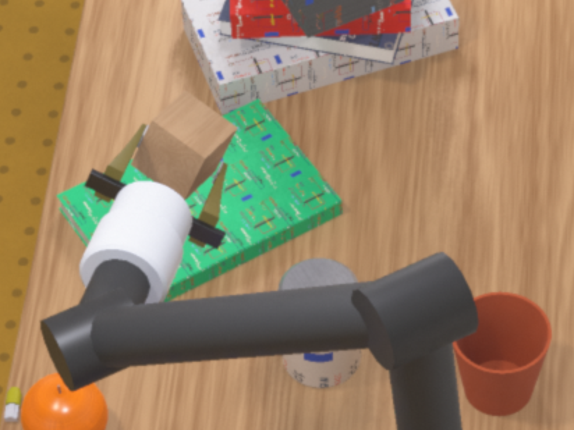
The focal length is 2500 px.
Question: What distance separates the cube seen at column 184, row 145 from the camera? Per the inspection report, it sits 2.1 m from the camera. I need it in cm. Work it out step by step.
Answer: Distance ~ 210.0 cm (your figure)
So the depth is 210.0 cm.
